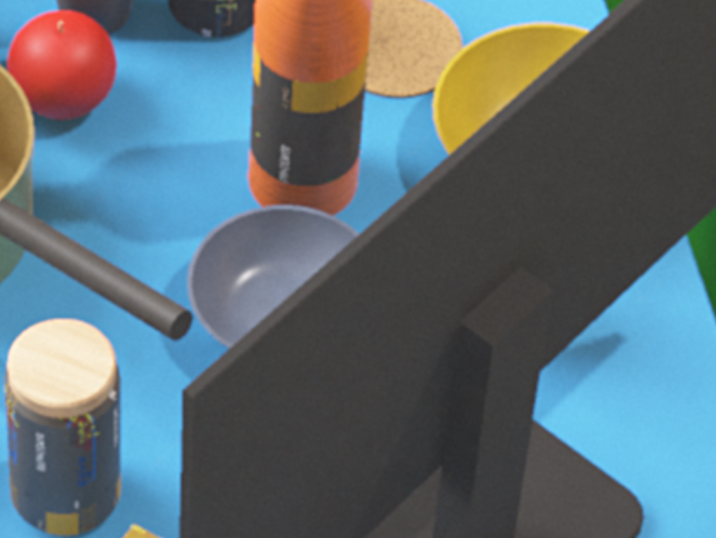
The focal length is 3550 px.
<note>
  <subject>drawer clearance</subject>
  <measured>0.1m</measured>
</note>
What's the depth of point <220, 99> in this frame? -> 2.5m
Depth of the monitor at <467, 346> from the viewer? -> 2.06m
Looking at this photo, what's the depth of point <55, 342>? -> 2.18m
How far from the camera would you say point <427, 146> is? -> 2.48m
